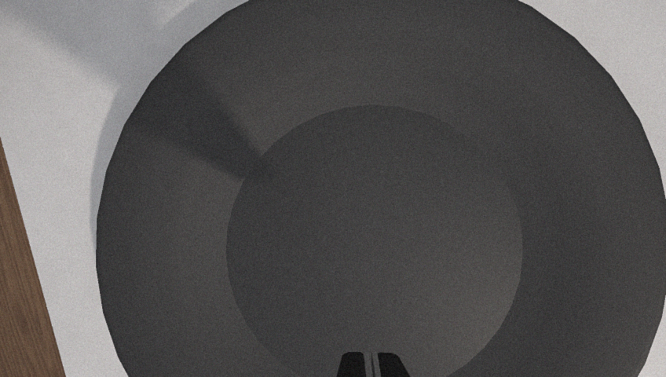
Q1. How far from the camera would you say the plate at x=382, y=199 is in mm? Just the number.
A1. 193

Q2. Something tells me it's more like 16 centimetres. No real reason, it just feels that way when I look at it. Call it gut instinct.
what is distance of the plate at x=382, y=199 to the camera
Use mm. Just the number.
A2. 193

